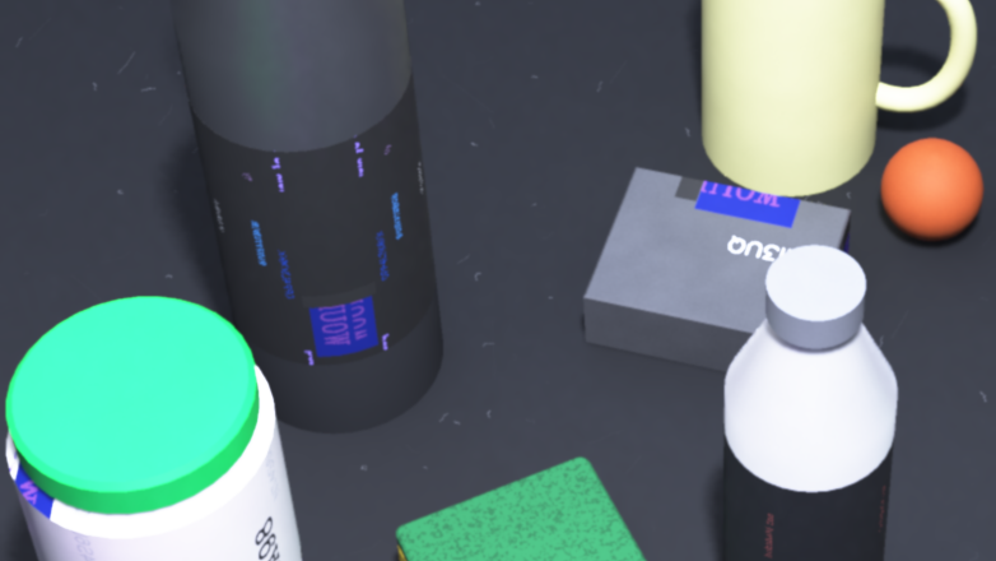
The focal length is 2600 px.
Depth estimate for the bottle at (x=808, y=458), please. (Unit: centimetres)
80.2 cm

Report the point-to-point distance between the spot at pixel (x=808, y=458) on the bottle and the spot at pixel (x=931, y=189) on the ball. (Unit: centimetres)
21.5 cm

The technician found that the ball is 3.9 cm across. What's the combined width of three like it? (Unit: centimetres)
11.7 cm

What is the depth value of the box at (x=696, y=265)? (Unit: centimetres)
98.9 cm

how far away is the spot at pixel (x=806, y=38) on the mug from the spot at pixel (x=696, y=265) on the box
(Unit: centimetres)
9.6 cm

